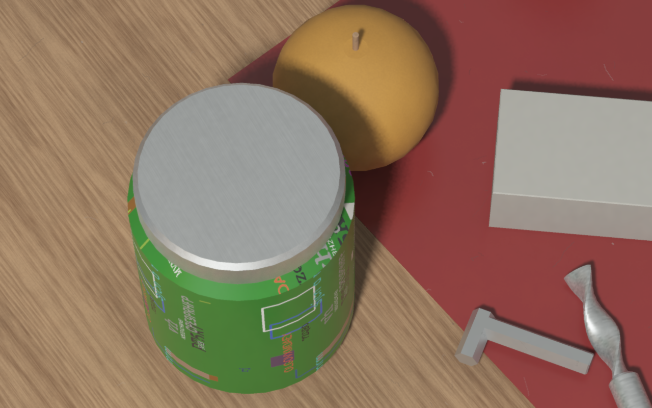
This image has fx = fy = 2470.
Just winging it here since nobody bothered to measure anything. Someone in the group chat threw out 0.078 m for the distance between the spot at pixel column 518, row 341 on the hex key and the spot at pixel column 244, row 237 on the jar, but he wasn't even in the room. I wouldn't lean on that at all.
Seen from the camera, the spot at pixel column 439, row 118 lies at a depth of 1.04 m.
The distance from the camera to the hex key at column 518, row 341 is 0.983 m.
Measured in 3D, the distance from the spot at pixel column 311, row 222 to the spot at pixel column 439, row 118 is 0.162 m.
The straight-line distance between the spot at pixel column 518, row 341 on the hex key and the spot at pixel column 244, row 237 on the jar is 0.148 m.
